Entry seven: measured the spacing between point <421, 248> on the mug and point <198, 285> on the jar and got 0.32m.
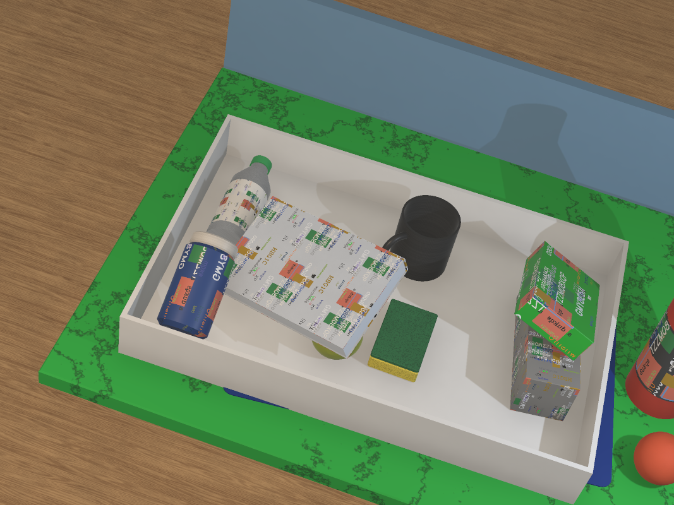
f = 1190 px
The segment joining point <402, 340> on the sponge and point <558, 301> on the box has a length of 0.21m.
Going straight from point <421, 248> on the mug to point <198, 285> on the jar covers 0.32m.
